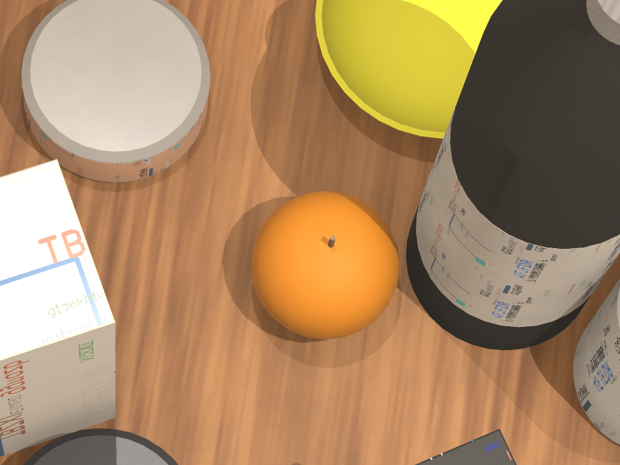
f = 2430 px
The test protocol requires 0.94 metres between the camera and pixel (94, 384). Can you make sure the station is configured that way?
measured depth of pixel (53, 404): 1.019 metres
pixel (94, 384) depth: 1.012 metres
